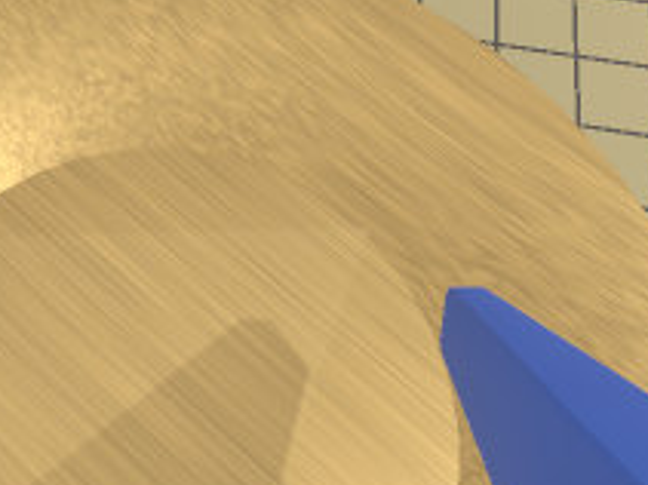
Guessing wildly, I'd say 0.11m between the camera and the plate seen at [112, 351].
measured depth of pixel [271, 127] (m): 0.17
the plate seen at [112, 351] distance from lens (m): 0.15
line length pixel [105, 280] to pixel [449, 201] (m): 0.05
